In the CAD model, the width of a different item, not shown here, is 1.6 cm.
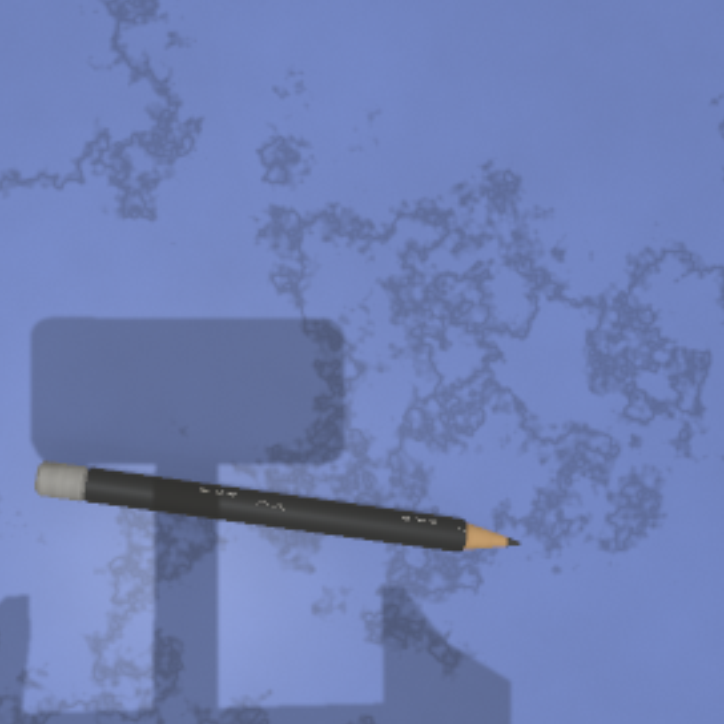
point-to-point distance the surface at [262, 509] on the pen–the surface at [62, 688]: 6.8 cm
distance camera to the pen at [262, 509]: 17 cm
